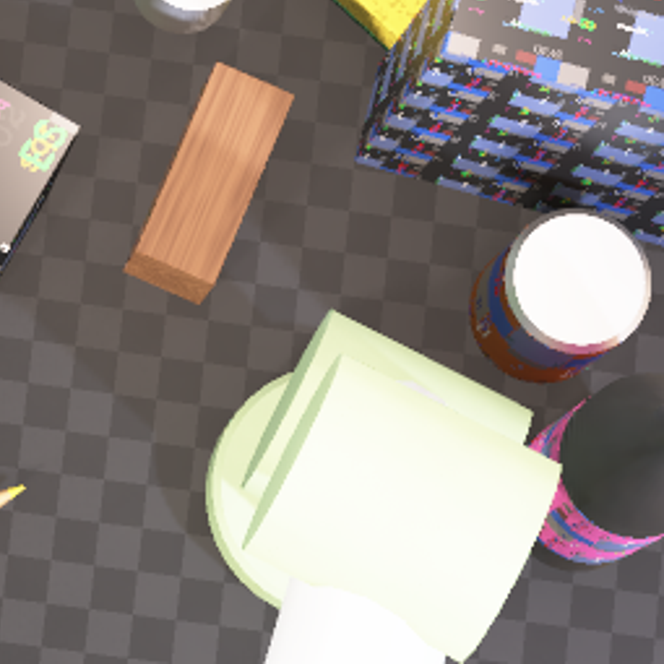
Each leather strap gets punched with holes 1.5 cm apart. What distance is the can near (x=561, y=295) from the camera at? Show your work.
Real size ~ 7.2 cm
Edge pixels: (510, 242), (608, 350)
Apparent size = sqrt((608 - 510)**2 + (350 - 242)**2) = 146 px
Focal length ~ 4760 px
Distance = focal length * real size / apparent size = 4760 * 7.2 / 146 = 234.7 cm
